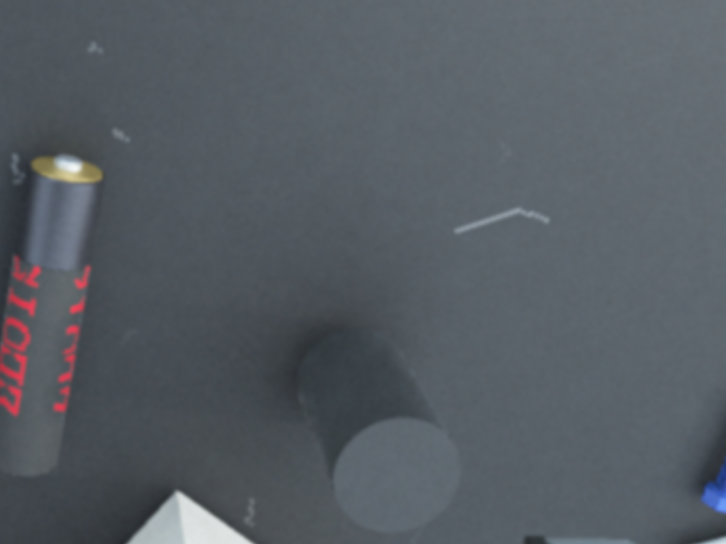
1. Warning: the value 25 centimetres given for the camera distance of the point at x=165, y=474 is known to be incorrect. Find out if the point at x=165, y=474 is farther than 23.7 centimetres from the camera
No.
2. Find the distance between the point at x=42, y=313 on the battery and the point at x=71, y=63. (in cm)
3.4
